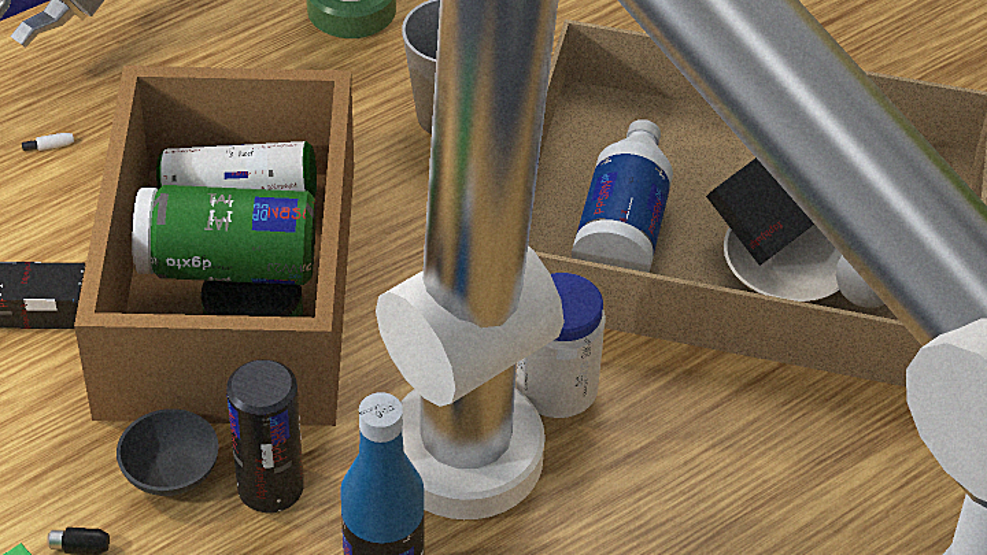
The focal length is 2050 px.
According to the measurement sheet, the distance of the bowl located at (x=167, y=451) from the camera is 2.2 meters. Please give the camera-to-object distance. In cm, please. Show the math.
Distance ≈ 220.0 cm (from the question)
Answer: 220.0 cm
